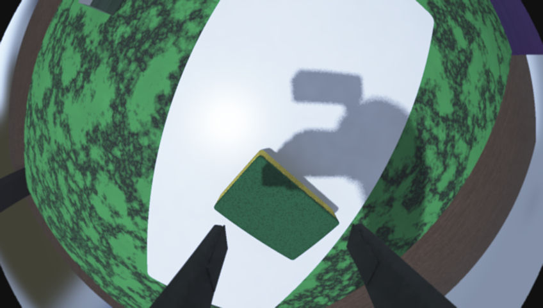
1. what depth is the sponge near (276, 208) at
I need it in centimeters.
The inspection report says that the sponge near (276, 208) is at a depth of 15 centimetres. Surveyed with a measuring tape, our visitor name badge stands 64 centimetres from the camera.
15 centimetres
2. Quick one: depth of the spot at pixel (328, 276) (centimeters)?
21.3 centimetres
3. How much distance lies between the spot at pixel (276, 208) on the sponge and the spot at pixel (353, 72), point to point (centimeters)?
14.1 centimetres
